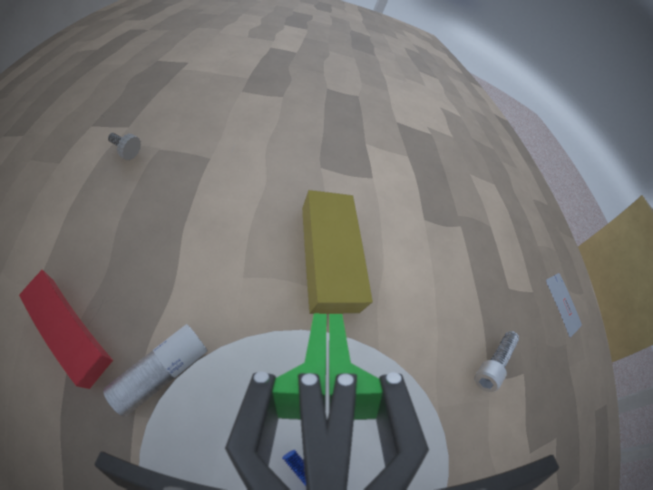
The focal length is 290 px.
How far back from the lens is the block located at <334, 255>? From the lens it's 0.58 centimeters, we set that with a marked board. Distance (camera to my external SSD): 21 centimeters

About 20.1 centimeters, going by the photo. Is 0.58 centimeters a typo?

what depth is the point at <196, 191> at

about 22.4 centimeters

